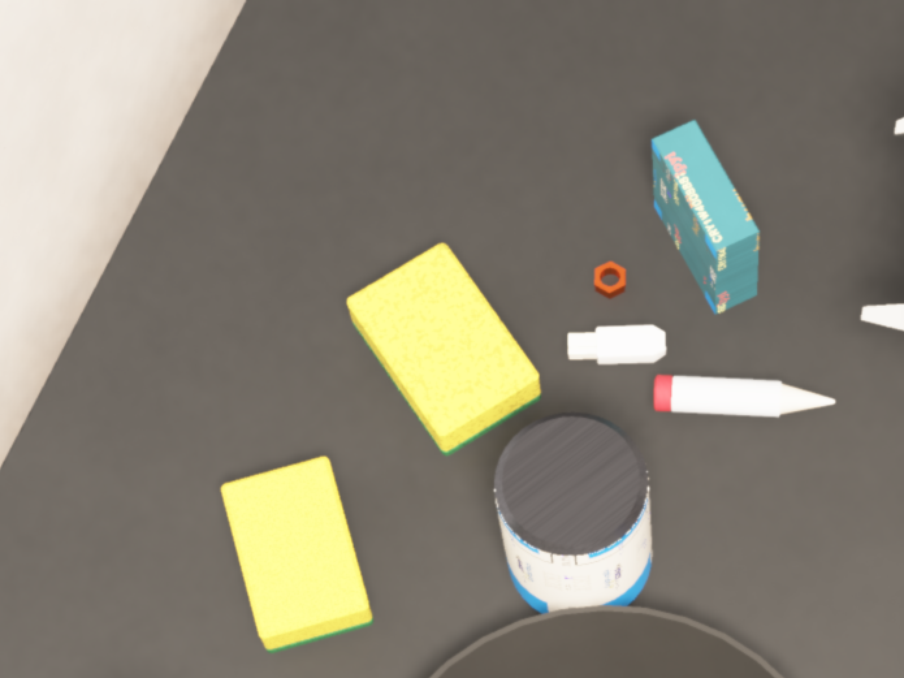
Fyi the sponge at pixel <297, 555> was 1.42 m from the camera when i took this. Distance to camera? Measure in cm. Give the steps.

Depth = 142.0 cm (from the question)
So the depth is 142.0 cm.
